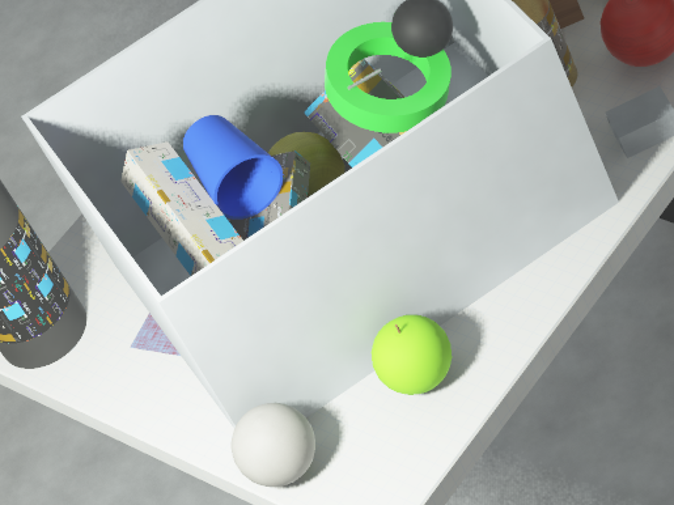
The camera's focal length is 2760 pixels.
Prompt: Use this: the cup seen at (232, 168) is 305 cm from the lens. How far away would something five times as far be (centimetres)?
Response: 1525 centimetres

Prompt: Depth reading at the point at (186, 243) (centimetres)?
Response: around 303 centimetres

